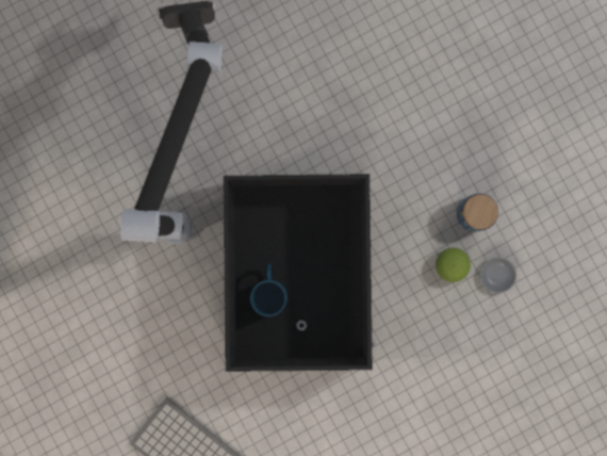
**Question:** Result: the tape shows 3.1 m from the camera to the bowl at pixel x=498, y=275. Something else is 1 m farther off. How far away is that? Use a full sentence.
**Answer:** That would be 4.1 m.

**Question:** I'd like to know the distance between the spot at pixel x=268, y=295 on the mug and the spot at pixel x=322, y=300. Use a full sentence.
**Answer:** Measured point to point, the spot at pixel x=268, y=295 on the mug and the spot at pixel x=322, y=300 are 0.14 m apart.

